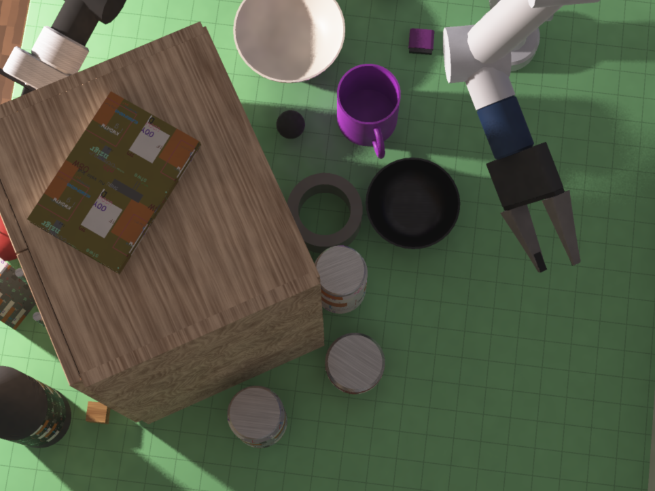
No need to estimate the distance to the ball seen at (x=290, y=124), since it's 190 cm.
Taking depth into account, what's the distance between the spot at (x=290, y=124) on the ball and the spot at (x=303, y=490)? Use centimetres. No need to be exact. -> 53
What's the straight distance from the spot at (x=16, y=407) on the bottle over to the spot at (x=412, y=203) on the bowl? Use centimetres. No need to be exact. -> 65
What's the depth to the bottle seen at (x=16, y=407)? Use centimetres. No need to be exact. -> 160
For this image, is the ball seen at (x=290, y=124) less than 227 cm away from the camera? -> Yes.
